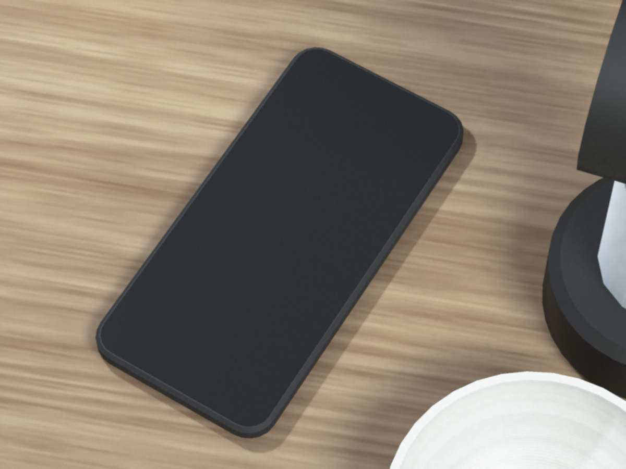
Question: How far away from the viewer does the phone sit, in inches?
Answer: roughly 31.8 inches

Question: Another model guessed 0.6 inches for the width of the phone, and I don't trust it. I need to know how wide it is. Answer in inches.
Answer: roughly 3 inches

